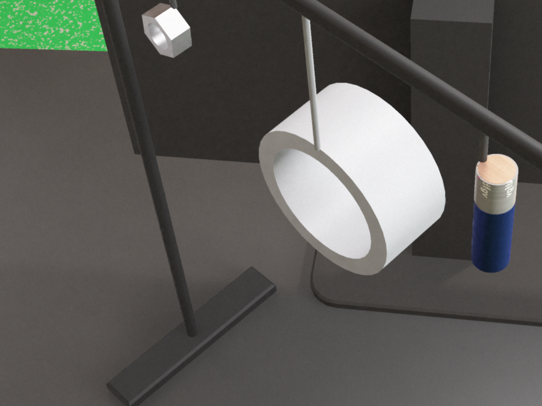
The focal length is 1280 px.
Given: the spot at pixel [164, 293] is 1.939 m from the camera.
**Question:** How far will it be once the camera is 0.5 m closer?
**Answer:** 1.439 m

